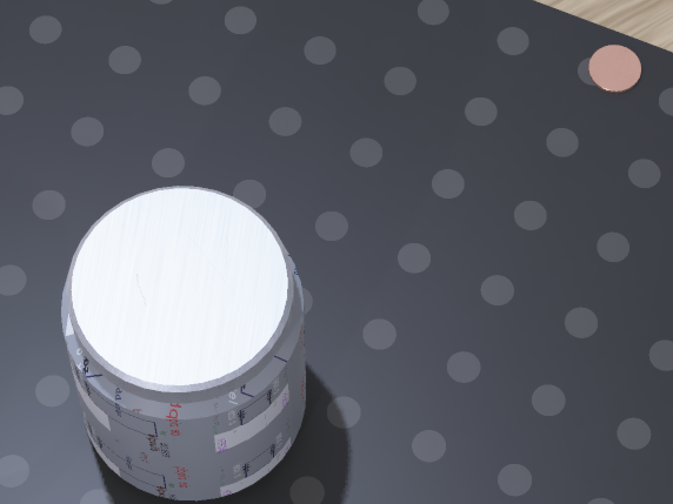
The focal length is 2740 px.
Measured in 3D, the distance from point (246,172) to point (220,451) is 6.1 inches.
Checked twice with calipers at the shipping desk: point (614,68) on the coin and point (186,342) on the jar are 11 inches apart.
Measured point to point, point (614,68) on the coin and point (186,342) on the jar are 11 inches apart.
